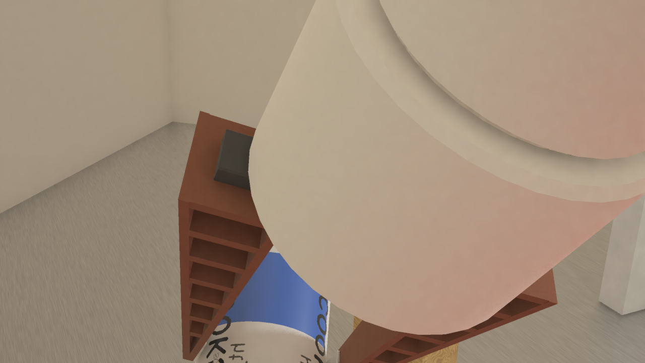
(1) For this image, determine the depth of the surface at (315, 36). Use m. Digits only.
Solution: 0.147
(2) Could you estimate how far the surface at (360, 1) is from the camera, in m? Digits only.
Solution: 0.138
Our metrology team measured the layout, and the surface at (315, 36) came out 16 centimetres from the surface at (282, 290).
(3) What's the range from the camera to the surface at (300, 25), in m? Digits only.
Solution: 3.919
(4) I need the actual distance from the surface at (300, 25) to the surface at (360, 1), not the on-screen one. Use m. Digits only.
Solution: 3.866
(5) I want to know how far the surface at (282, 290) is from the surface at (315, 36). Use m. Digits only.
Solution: 0.16
